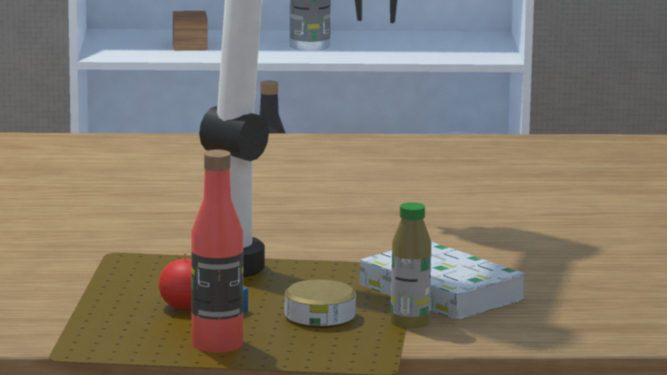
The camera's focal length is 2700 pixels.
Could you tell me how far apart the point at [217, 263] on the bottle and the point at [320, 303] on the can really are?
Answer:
0.16 m.
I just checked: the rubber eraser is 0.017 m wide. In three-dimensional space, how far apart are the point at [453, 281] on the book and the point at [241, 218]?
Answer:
0.29 m.
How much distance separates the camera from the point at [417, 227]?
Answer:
3.18 m.
